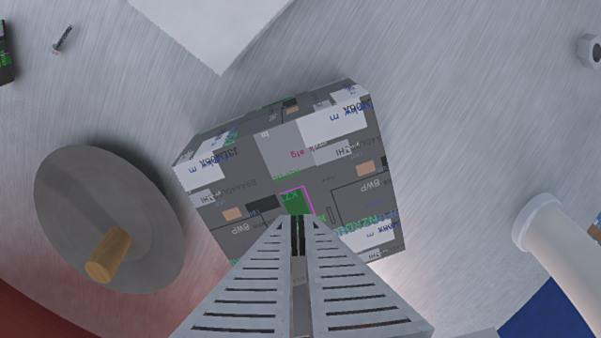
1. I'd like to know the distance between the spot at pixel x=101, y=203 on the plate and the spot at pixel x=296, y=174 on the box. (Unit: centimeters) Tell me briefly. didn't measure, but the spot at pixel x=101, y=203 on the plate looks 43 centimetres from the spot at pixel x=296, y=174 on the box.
Looks like 23 centimetres.
